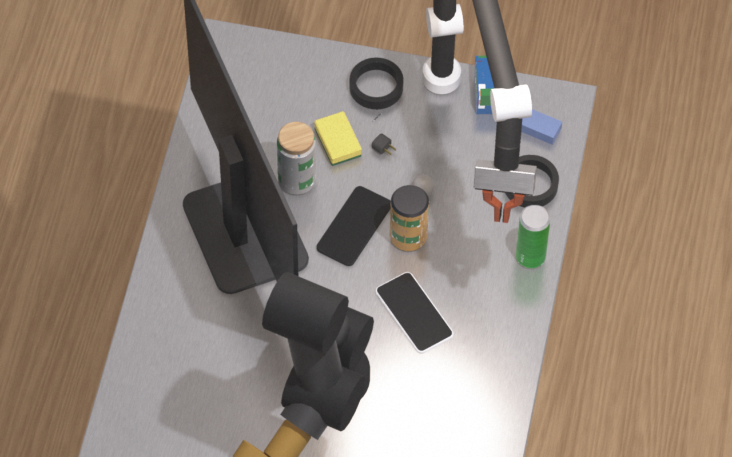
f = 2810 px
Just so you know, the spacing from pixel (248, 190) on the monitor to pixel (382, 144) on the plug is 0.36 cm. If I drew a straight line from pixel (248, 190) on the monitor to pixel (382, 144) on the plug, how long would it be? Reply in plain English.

Roughly 0.36 m. The 0.36 cm figure must have the wrong number or unit.

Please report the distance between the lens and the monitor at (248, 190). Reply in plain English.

Roughly 4.76 m.

